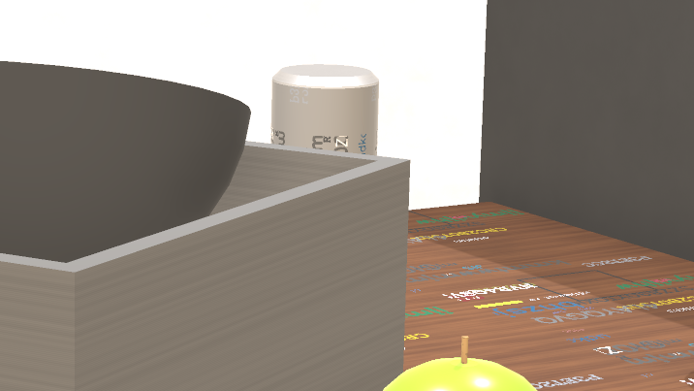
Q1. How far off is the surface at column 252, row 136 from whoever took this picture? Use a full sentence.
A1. The depth at the surface at column 252, row 136 is 368.4cm.

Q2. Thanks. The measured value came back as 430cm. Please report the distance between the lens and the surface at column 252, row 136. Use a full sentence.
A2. The surface at column 252, row 136 has a depth from the camera of 430cm.

